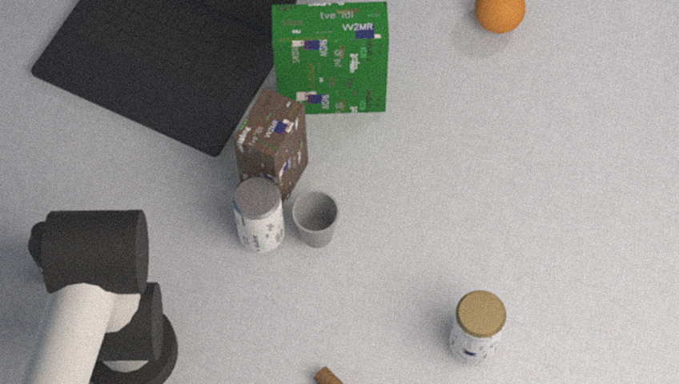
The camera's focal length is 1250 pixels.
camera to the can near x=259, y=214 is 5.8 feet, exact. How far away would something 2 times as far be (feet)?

That would be 11.6 feet.

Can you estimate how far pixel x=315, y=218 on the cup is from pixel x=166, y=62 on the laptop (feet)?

Straight line: 1.2 feet.

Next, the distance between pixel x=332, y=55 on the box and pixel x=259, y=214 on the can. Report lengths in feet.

Straight line: 0.8 feet.

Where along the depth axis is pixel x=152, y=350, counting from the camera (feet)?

The camera is 5.4 feet from pixel x=152, y=350.

